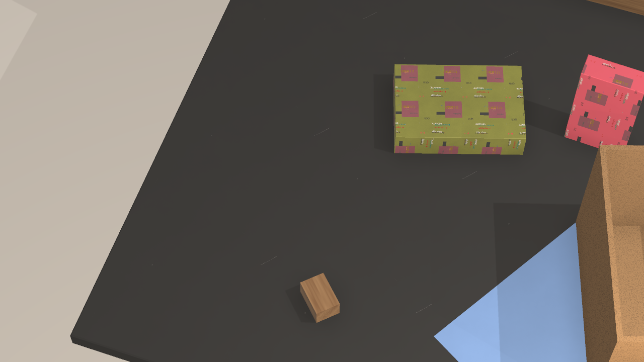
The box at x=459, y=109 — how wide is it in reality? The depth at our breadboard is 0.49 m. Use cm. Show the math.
Distance from the camera ~ 225.7 cm
Edges: (393, 108), (524, 110)
Size in pixels = sqrt((524 - 393)**2 + (110 - 108)**2) = 131 px
Focal length ~ 1450 px
Physical size = distance from the camera * size in pixels / focal length = 225.7 * 131 / 1450 = 20.4 cm
